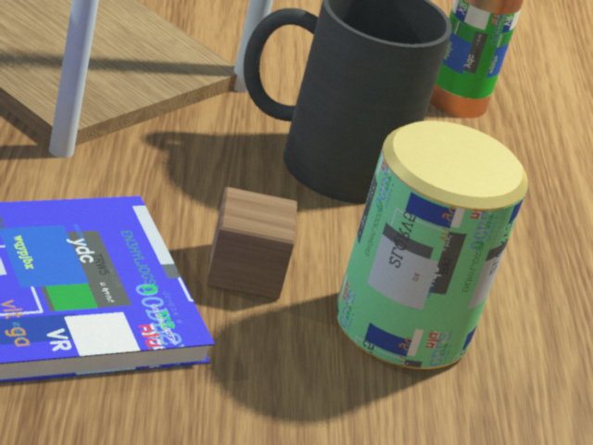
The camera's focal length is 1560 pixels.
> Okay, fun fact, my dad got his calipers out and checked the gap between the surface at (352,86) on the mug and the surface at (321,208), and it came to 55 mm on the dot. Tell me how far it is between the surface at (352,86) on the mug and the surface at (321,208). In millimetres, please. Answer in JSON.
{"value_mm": 55}
